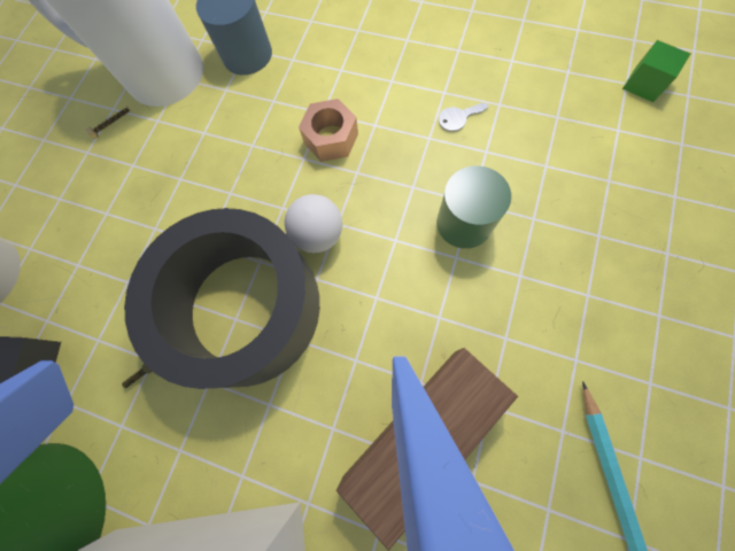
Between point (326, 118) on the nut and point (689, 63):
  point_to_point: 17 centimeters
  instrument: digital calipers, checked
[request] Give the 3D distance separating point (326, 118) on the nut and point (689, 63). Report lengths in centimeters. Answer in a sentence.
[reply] Point (326, 118) on the nut and point (689, 63) are 17cm apart.
